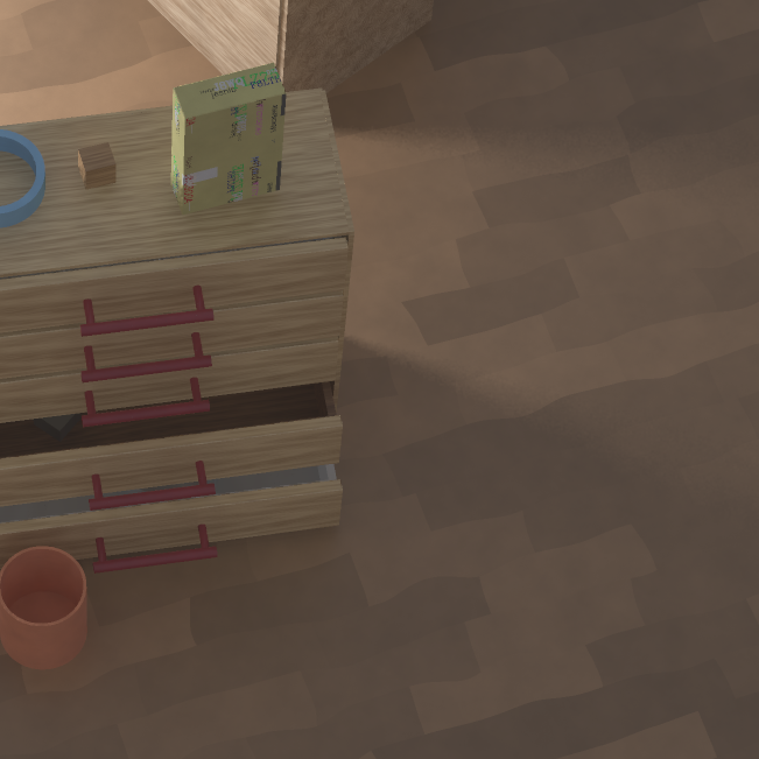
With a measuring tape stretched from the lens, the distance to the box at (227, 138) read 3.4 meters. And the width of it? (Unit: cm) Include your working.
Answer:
Distance = 340.0 cm (your figure)
Opposite edges: (171, 152), (283, 124)
Apparent span = √((283 − 171)² + (152 − 124)²) = 115 px
Focal length ≈ 3800 px
Real span = distance × apparent span ÷ focal length = 340.0 × 115 ÷ 3800 = 10.3 cm
